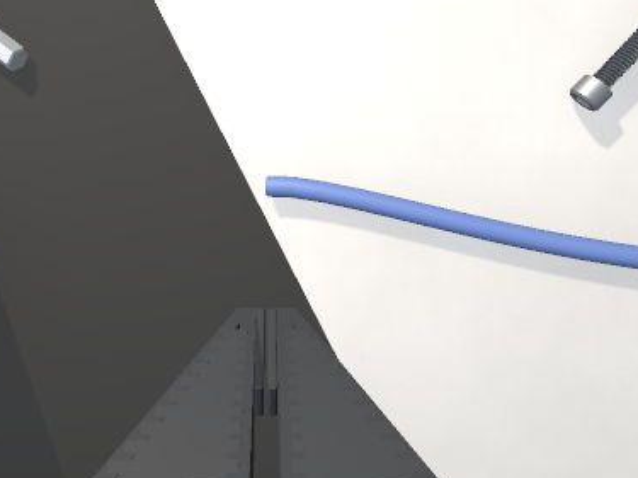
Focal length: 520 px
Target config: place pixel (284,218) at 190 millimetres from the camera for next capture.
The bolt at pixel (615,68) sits 148 millimetres from the camera.
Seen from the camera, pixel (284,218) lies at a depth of 176 millimetres.
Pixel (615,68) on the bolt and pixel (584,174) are 30 millimetres apart.
